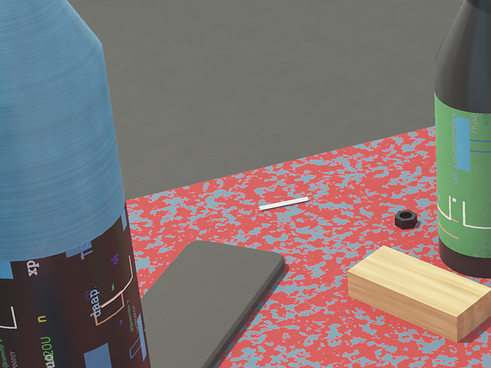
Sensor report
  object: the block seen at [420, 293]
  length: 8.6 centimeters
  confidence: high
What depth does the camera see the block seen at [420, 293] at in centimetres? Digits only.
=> 85.8
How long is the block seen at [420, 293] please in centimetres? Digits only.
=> 8.6
